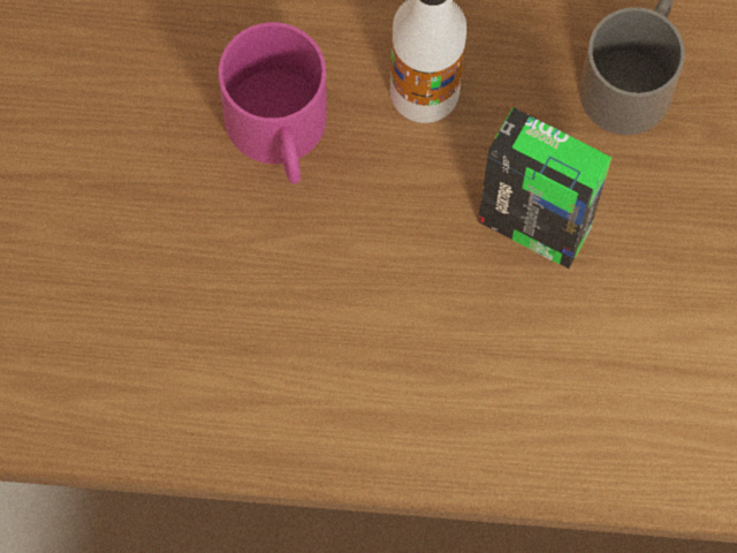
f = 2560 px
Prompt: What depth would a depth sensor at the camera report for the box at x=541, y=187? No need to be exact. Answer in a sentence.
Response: The depth at the box at x=541, y=187 is 2 m.

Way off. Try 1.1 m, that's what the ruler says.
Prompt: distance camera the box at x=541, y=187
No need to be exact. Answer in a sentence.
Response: Relative to the camera, the box at x=541, y=187 sits at a depth of 1.1 m.

